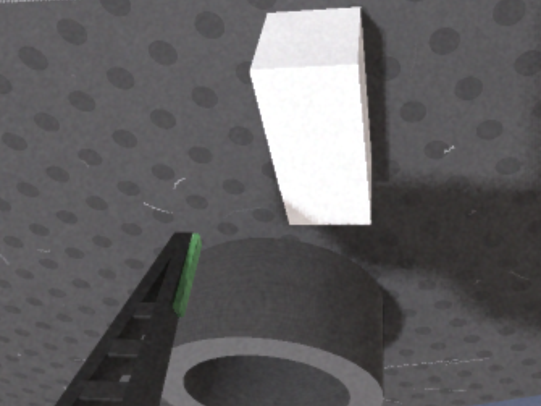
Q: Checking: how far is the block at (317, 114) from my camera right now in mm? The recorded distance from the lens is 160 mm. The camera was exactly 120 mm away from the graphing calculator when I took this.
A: 160
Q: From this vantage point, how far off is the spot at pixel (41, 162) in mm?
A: 249
